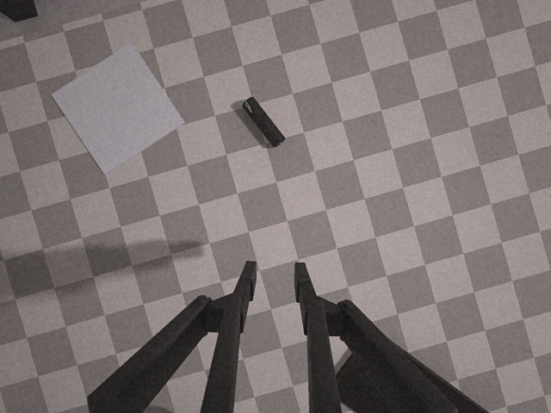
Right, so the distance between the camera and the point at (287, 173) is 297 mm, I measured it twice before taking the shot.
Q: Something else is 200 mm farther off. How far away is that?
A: 497 mm
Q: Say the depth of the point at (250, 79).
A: 296 mm
